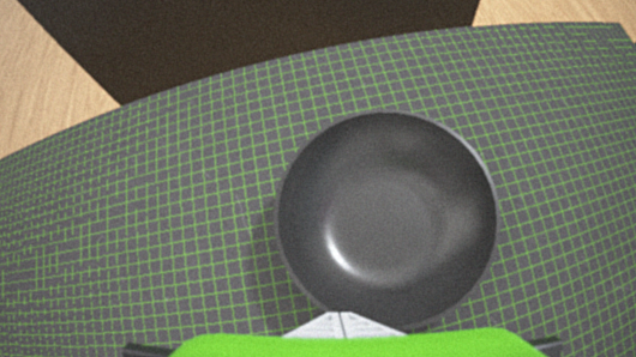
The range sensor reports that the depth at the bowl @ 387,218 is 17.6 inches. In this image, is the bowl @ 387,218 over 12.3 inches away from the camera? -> Yes.
